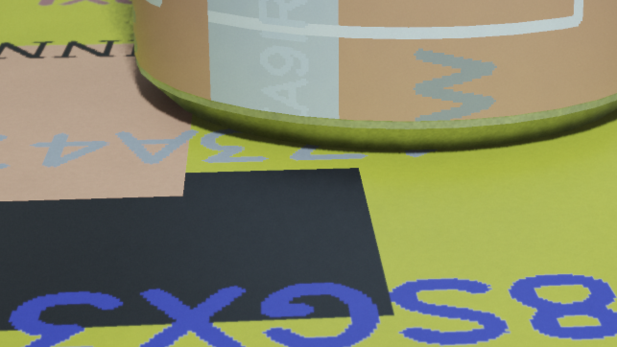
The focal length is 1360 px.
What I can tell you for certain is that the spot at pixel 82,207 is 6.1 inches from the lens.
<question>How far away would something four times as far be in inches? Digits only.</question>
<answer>24.4</answer>
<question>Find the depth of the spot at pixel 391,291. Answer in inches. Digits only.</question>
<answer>5.2</answer>
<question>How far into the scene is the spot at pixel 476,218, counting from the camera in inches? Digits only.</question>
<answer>5.9</answer>
